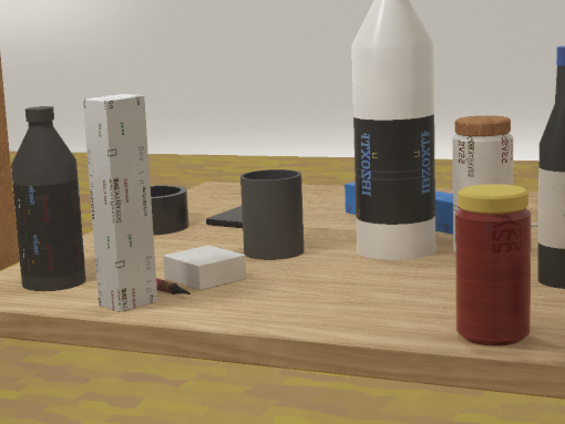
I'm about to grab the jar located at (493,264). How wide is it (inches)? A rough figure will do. 2 inches.
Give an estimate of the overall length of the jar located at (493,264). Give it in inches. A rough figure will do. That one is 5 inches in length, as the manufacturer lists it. 5 inches.
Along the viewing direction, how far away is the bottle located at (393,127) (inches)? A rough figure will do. 45 inches.
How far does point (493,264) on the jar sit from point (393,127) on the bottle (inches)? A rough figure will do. 12 inches.
